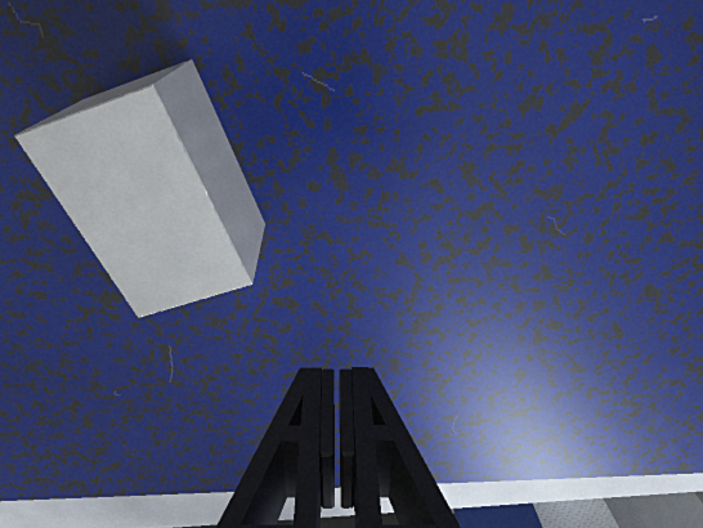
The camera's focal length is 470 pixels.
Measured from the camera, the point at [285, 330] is 18.3 cm away.
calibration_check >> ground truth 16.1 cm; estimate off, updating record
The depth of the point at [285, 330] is 16.1 cm.
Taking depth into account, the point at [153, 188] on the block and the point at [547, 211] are 11 cm apart.
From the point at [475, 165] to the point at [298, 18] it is 6.1 cm.
